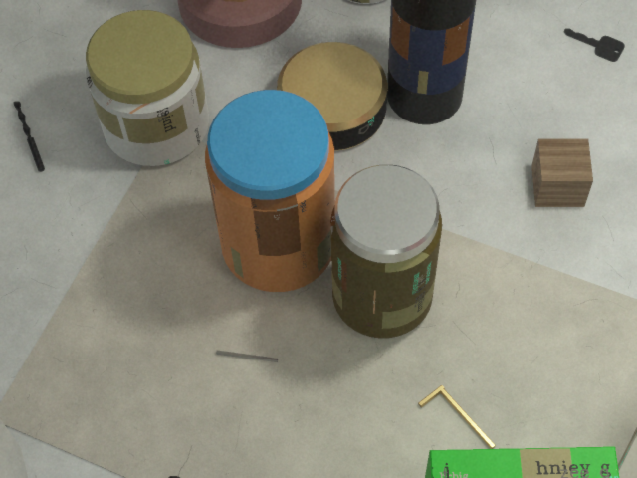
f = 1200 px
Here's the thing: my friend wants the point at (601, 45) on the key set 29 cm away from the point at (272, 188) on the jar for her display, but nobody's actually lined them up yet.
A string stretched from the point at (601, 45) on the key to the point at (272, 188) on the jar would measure 36.2 cm.
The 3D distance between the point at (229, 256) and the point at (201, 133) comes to 12 cm.
